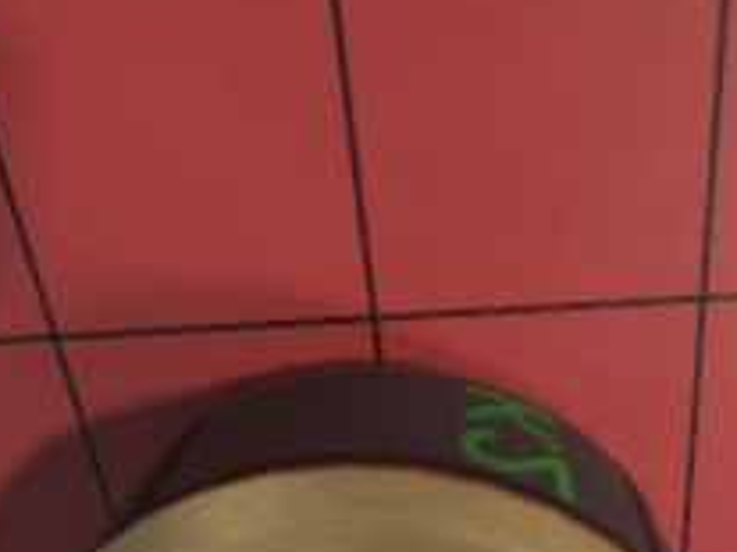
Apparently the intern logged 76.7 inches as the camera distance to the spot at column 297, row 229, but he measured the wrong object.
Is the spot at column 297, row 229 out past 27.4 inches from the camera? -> No
